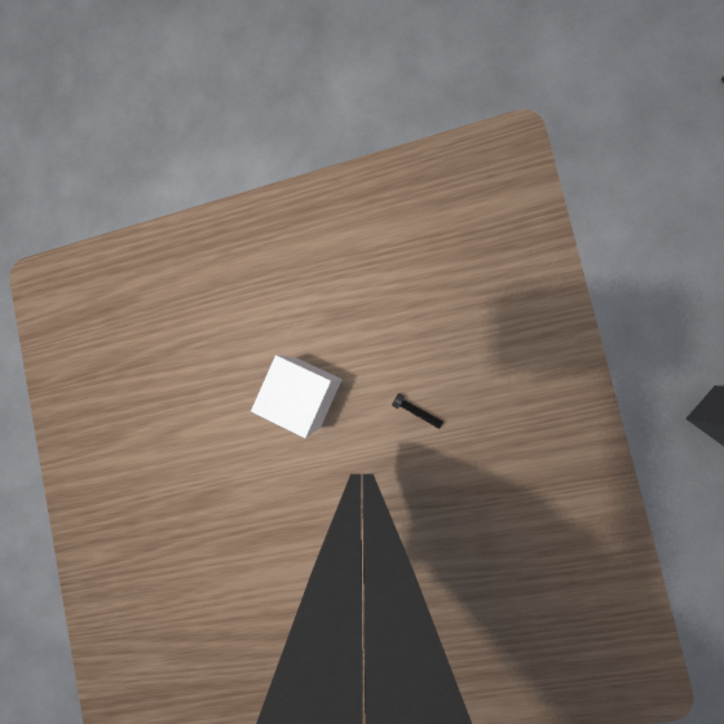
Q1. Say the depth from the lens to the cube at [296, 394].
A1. ~174 mm

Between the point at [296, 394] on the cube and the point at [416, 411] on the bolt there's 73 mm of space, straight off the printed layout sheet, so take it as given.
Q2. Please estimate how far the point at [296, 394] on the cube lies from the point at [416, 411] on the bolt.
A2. 73 mm

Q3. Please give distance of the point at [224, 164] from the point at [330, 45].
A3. ~106 mm

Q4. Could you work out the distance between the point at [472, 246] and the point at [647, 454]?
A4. ~160 mm

